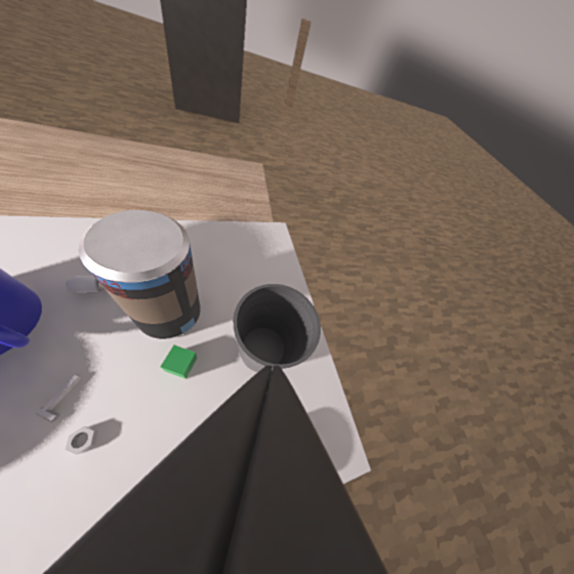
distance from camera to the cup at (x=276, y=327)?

The distance between the lens and the cup at (x=276, y=327) is 25.6 centimeters.

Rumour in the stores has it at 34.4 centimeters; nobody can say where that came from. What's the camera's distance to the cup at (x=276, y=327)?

The camera is separated from the cup at (x=276, y=327) by 25.6 centimeters.

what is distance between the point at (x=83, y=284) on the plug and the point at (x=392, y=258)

The Euclidean distance from the point at (x=83, y=284) on the plug to the point at (x=392, y=258) measures 151.1 centimeters.

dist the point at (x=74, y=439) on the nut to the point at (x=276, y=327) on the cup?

Straight-line distance, the point at (x=74, y=439) on the nut to the point at (x=276, y=327) on the cup: 19.4 centimeters.

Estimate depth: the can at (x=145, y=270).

The distance from the camera to the can at (x=145, y=270) is 13.7 centimeters.

